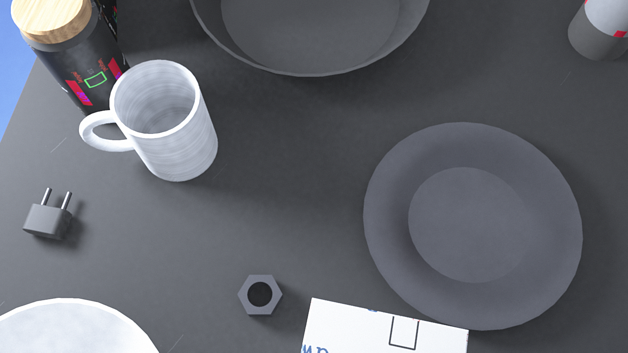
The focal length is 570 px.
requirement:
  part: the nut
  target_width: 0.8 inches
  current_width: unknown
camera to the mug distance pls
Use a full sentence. The mug has a depth from the camera of 20.8 inches.
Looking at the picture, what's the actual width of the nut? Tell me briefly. The nut measures 1.2 inches across.
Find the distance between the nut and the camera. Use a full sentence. In camera coordinates, the nut has a depth of 18.6 inches.
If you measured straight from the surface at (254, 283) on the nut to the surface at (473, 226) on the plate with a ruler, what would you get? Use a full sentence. The distance from the surface at (254, 283) on the nut to the surface at (473, 226) on the plate is 7.7 inches.
